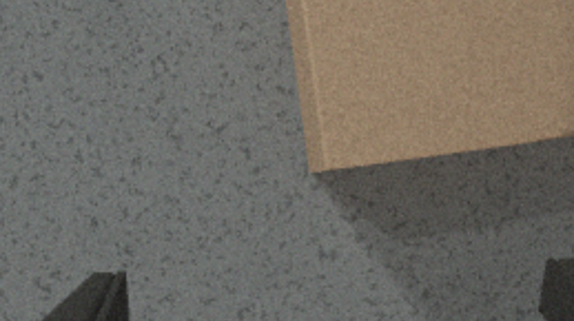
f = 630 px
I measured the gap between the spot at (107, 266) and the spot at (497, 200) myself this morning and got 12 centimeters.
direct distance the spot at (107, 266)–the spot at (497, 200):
12 centimeters.
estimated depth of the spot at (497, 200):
18.8 centimeters.
